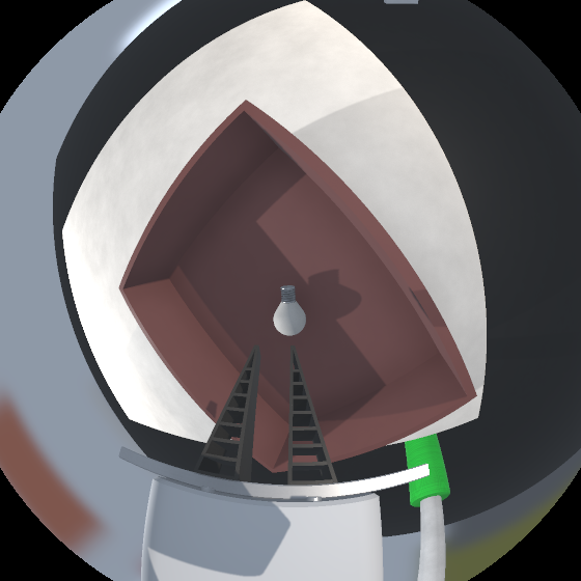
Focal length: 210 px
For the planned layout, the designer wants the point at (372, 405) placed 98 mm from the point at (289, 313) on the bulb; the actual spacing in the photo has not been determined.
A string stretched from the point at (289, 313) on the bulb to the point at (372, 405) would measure 135 mm.
